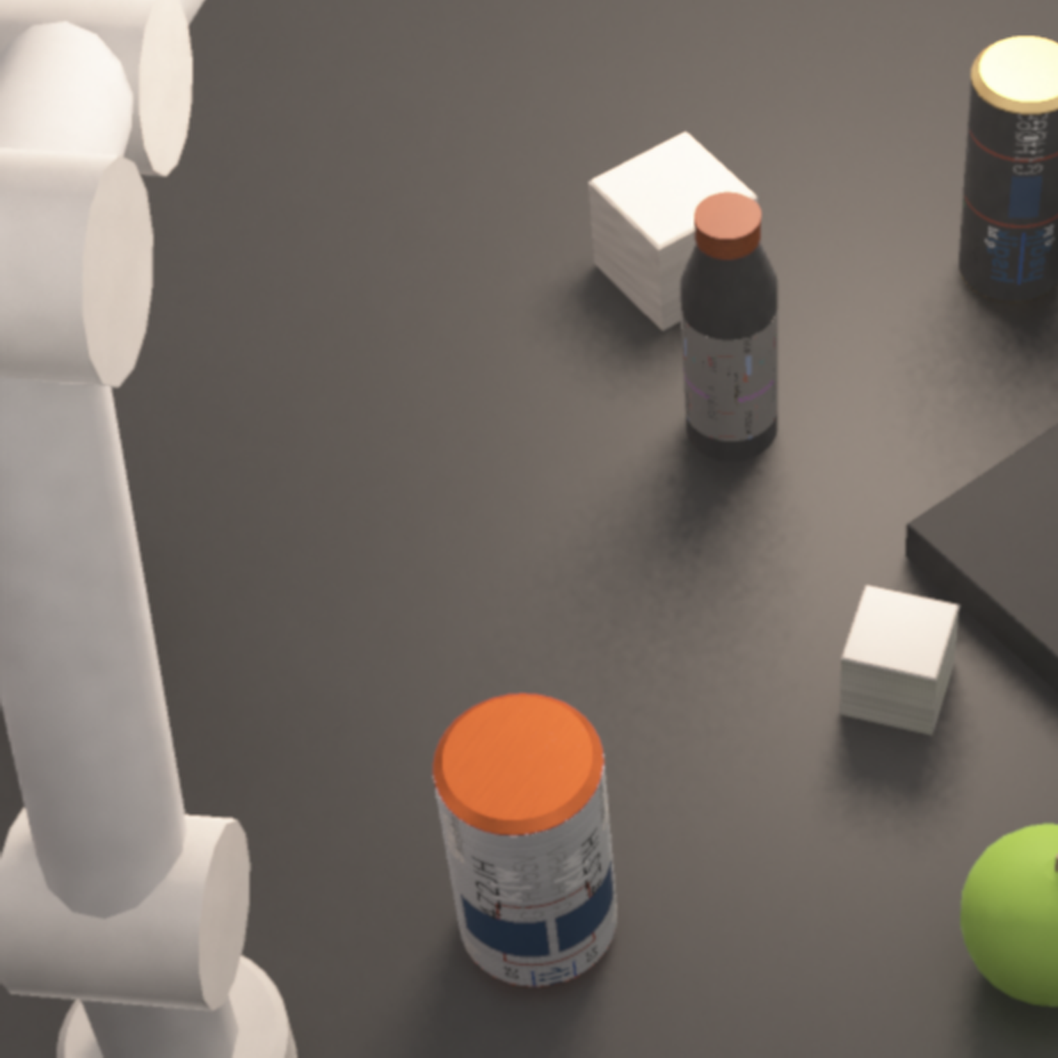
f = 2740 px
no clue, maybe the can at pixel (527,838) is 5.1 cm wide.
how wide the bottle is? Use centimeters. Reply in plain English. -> Width-wise, the bottle comes in at 4.4 cm.
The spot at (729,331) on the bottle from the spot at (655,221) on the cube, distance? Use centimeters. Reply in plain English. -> The direct distance between the spot at (729,331) on the bottle and the spot at (655,221) on the cube works out to 11.4 cm.
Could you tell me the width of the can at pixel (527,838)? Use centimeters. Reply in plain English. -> The width across the can at pixel (527,838) works out to 6.3 cm.
